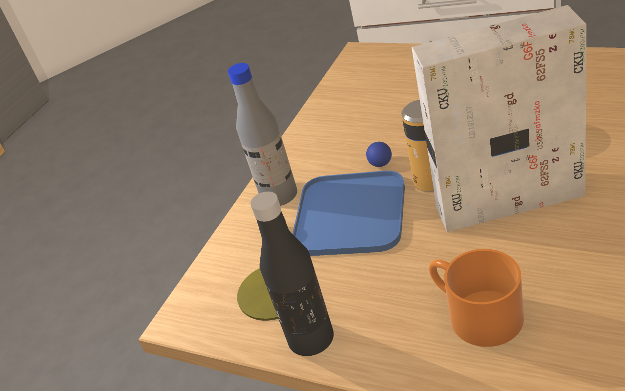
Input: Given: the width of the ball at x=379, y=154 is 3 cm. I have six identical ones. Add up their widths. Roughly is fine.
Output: 18 cm
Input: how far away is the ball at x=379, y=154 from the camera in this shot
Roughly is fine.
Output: 92 cm
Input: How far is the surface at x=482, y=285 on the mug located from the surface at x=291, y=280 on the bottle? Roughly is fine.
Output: 20 cm
